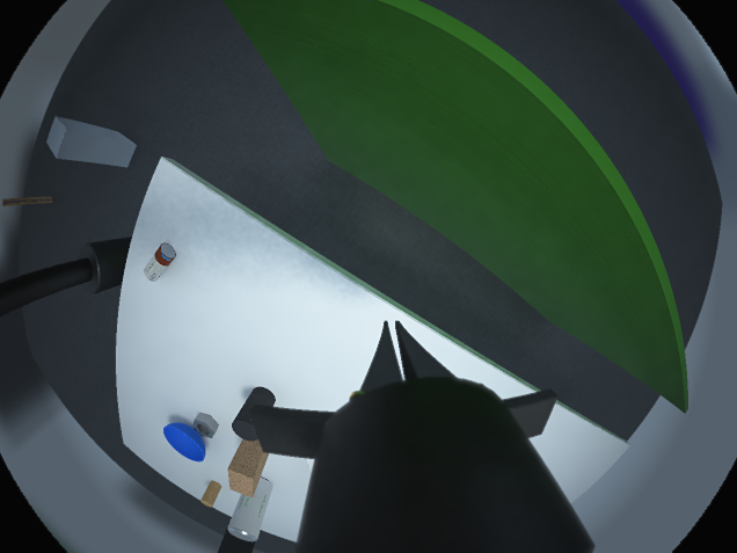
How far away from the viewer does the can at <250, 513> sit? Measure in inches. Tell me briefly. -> Depth: 10.3 inches.
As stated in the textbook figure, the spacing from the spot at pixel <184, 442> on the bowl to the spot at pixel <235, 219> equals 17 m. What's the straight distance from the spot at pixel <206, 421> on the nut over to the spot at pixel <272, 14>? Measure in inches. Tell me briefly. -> Estimated: 21.9 inches.
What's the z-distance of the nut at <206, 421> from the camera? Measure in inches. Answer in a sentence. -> It's 11.9 inches away.
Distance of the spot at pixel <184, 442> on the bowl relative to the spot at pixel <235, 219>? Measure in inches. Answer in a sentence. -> It looks closer to 17.2 inches, so I'd double-check that 17 m.
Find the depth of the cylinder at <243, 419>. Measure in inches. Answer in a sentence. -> I'd say 9.3 inches.
